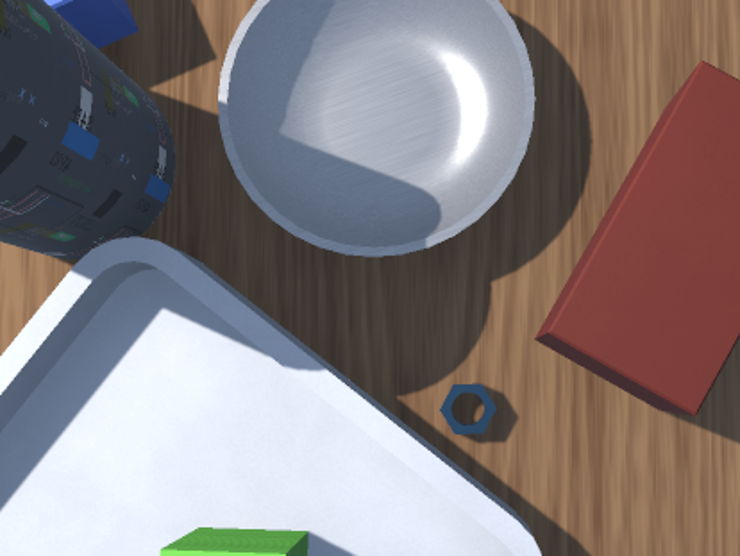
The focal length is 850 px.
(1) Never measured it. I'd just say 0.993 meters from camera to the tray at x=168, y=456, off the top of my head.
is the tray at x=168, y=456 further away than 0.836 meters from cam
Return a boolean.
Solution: False
